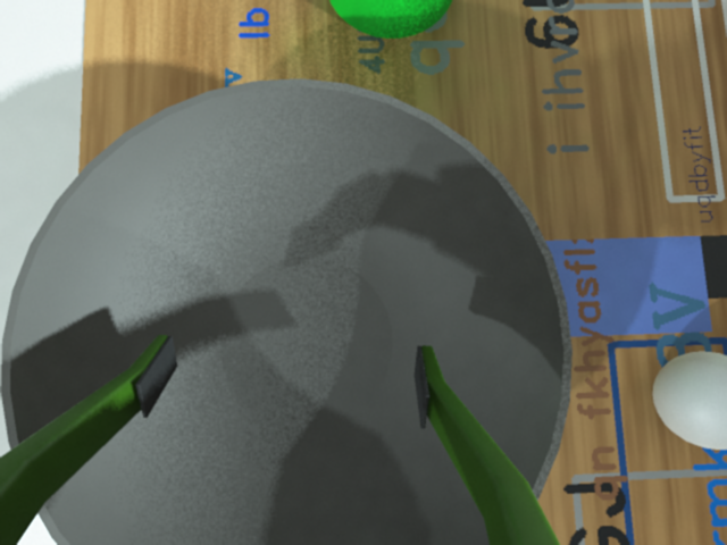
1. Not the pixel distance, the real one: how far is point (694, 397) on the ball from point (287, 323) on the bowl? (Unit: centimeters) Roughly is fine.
Roughly 17 cm.
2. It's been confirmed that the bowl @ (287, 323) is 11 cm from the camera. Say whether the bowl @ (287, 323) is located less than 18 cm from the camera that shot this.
Yes.
